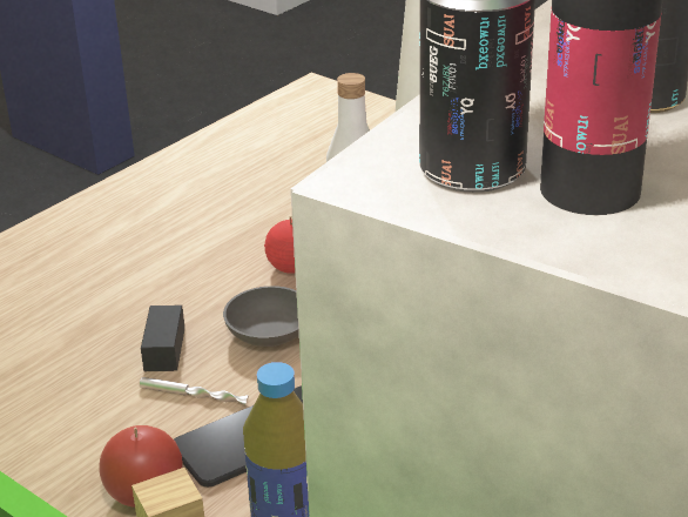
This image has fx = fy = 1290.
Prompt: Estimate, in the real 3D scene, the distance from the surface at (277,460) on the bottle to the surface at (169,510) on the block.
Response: I get 0.109 m.

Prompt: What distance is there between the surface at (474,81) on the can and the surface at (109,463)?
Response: About 0.57 m apart.

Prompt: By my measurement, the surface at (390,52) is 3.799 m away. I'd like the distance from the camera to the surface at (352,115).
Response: It's 1.398 m away.

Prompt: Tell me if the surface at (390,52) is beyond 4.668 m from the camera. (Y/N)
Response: N

